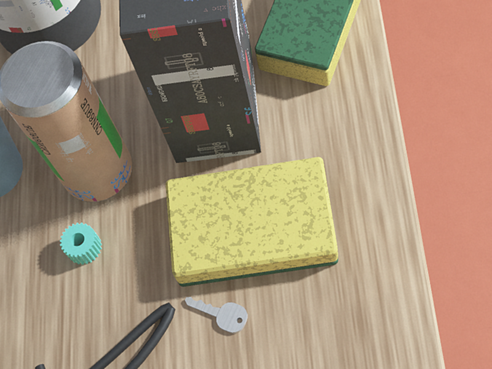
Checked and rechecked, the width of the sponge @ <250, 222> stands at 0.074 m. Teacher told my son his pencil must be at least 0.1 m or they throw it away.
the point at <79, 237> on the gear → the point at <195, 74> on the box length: 0.157 m
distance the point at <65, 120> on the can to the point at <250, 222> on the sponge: 0.141 m
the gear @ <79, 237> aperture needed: 0.024 m
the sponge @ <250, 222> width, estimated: 0.074 m
